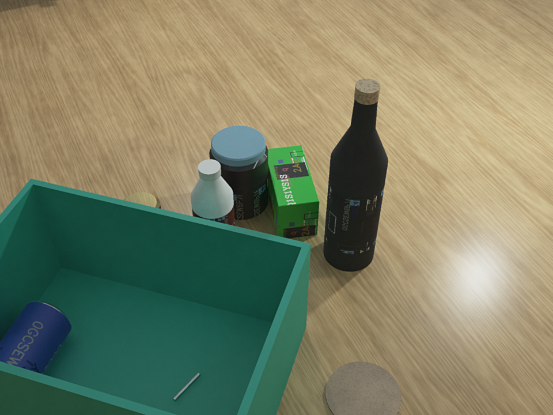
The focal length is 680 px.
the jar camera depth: 988 millimetres.
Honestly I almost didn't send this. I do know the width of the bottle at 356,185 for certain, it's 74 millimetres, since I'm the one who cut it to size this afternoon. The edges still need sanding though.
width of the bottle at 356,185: 74 millimetres.
